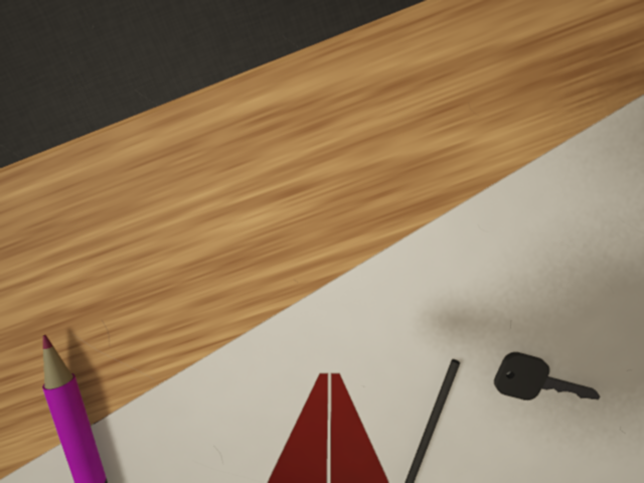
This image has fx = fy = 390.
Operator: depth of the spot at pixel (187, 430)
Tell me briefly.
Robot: Its depth is about 0.195 meters.
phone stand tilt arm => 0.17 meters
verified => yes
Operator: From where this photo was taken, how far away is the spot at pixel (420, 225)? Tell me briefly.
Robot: The camera is 0.171 meters from the spot at pixel (420, 225).
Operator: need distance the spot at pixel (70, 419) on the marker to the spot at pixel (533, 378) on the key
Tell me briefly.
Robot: ~0.218 meters
